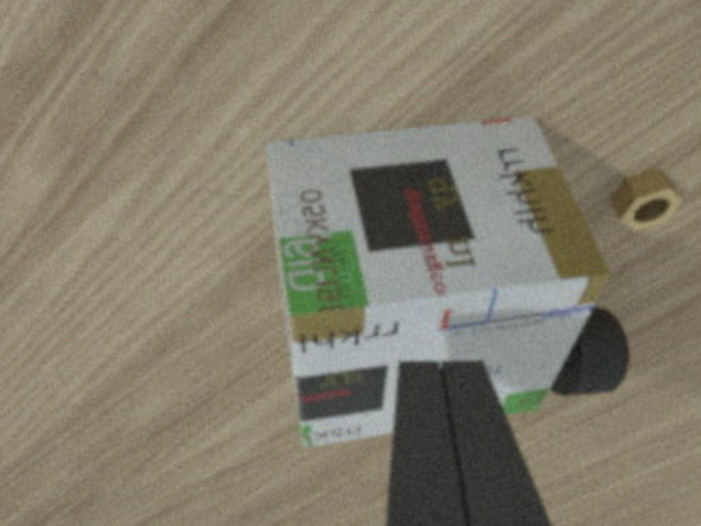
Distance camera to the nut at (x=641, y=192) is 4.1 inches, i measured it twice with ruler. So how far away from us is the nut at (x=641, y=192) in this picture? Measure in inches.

4.1 inches

